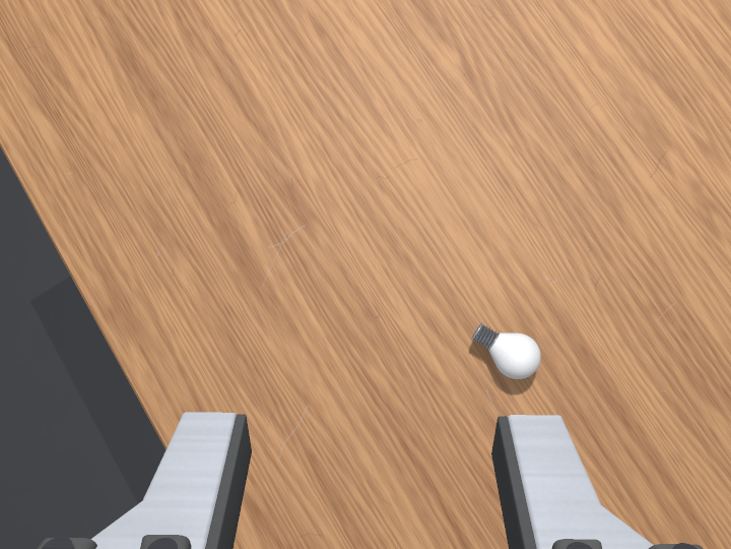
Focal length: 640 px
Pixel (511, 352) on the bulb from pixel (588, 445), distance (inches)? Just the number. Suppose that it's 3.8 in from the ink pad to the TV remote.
3
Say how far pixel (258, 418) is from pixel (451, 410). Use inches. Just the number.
4.6
